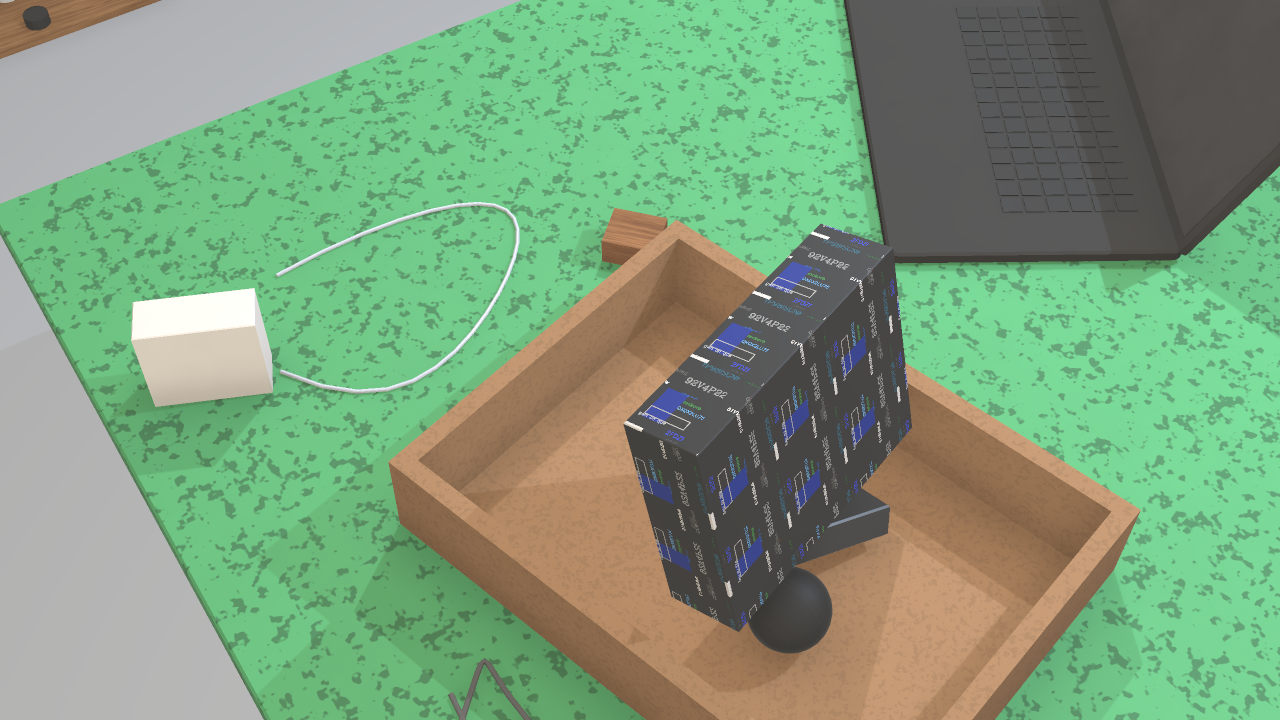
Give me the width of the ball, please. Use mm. Maybe 54 mm.
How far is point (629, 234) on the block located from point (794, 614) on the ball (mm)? About 379 mm apart.
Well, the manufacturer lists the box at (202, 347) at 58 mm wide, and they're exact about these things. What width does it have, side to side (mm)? No need to estimate: it's 58 mm.
